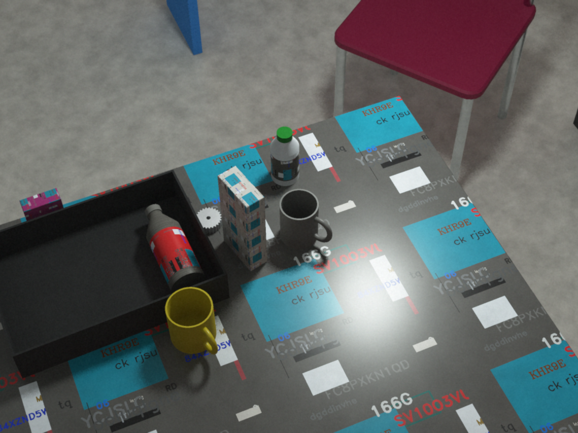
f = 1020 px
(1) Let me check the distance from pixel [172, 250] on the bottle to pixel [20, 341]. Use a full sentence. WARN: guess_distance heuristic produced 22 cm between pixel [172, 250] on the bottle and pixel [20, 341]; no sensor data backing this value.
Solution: The Euclidean distance from pixel [172, 250] on the bottle to pixel [20, 341] measures 30 cm.
